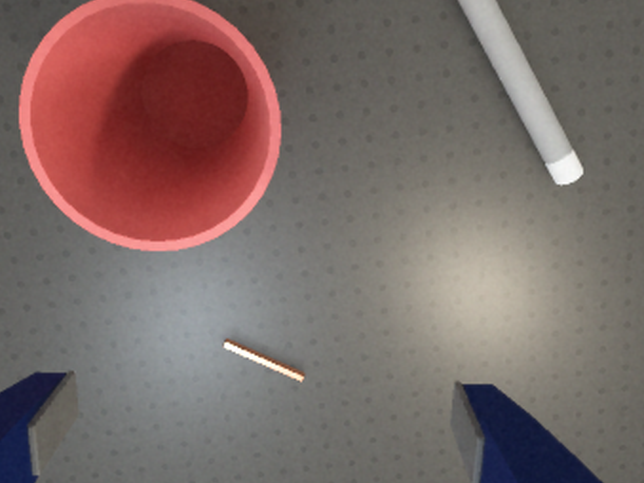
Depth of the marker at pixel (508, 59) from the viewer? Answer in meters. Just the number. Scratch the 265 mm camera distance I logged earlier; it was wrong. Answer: 0.278
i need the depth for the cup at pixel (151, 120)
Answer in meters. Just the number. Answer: 0.285
